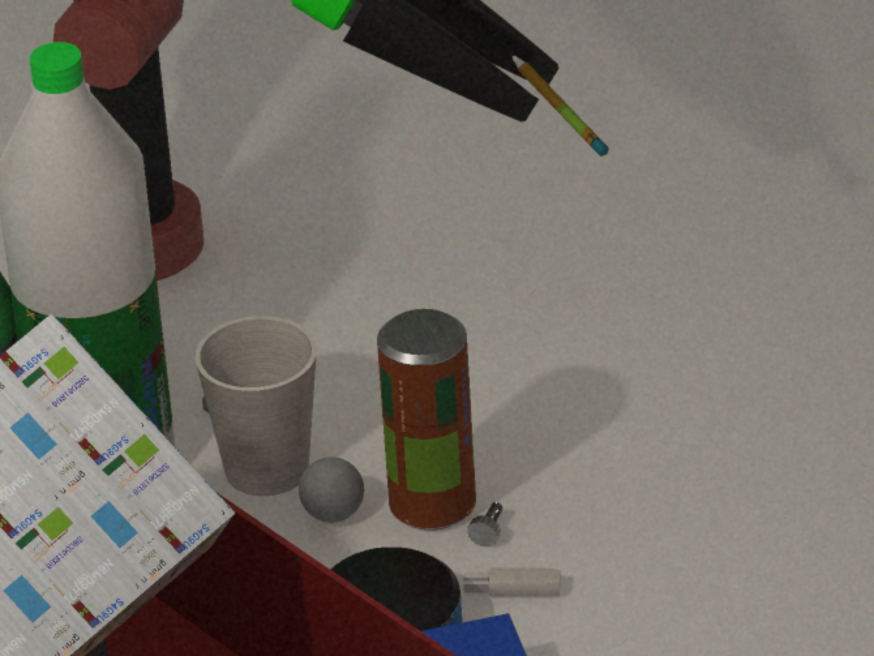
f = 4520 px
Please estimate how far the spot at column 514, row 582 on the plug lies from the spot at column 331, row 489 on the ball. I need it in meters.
0.13m
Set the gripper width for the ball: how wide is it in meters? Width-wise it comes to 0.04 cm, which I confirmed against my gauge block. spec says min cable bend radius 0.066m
About 0.04m, going by the photo. Is 0.04 cm a typo?
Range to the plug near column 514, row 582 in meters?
2.67m
